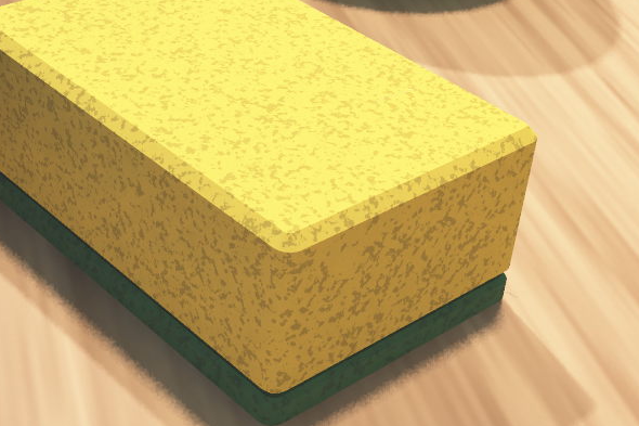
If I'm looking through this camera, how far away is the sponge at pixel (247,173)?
201 millimeters
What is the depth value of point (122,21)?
241 millimeters
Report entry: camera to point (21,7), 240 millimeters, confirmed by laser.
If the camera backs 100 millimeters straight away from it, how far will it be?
340 millimeters
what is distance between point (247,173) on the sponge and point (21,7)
68 millimeters
